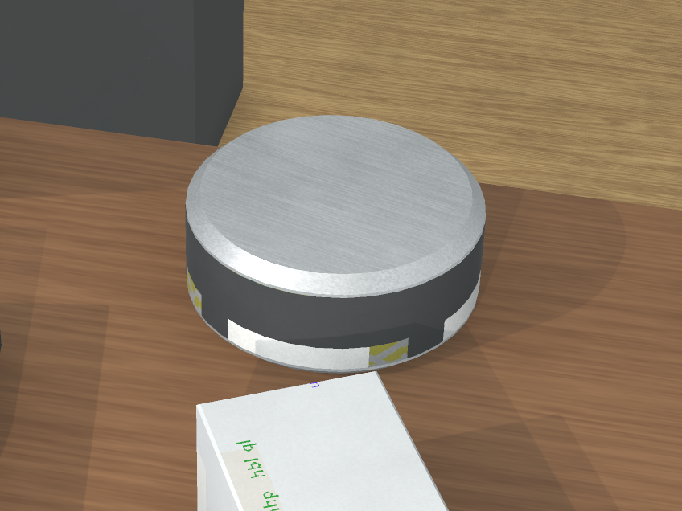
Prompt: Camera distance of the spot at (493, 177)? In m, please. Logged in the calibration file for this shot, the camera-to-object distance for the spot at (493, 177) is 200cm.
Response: 2m

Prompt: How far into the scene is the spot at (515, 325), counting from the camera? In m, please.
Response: around 0.604m

